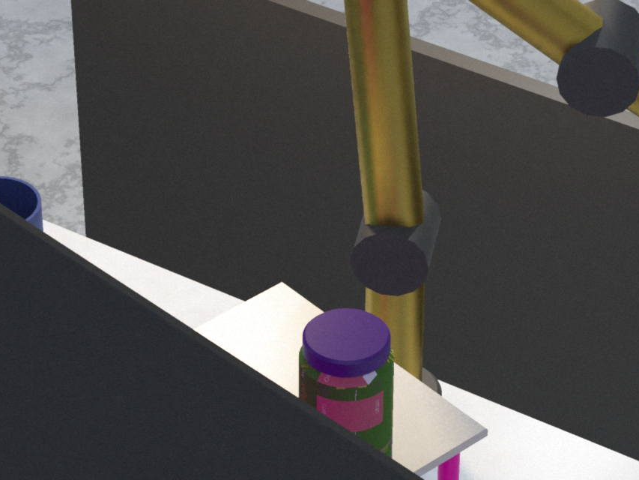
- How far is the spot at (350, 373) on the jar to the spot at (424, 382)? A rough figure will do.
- 0.4 meters
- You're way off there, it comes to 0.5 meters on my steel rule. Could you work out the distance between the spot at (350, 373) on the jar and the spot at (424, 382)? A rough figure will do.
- 0.5 meters
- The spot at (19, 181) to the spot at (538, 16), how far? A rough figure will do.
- 0.7 meters
